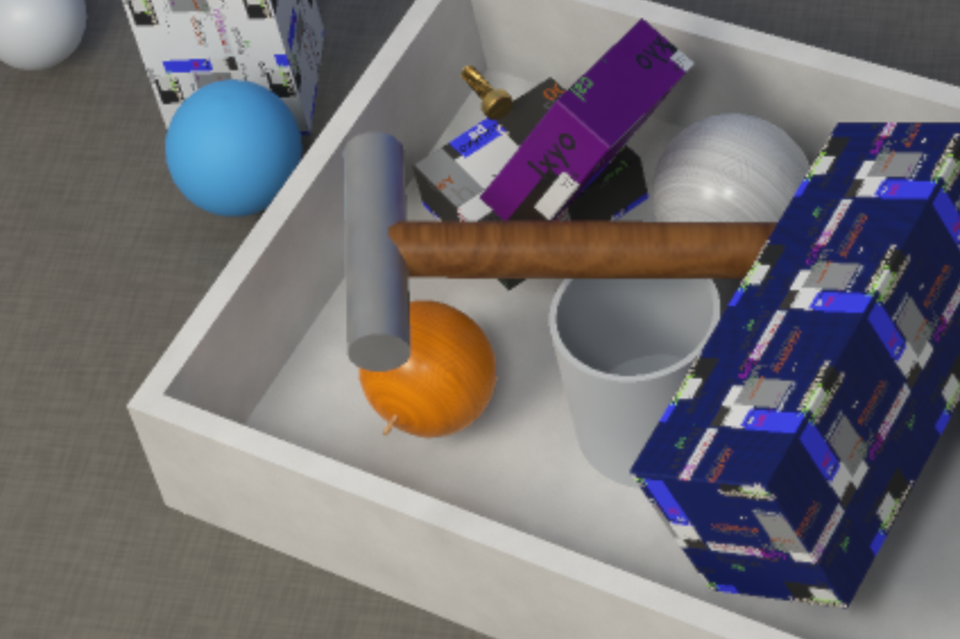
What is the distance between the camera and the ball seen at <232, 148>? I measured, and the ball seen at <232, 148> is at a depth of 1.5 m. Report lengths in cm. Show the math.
Depth: about 150.0 cm (given)
So the depth is 150.0 cm.
